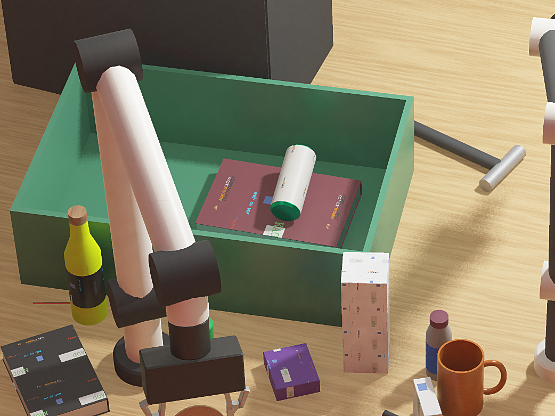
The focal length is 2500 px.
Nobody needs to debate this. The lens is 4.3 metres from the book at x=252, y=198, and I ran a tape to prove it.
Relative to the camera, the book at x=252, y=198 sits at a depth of 4.3 metres.
